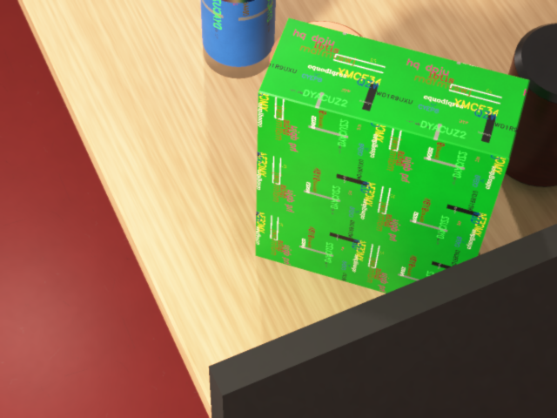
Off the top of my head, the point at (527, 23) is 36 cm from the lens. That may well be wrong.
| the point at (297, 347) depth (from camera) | 70 cm |
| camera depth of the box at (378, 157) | 73 cm |
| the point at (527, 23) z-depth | 101 cm |
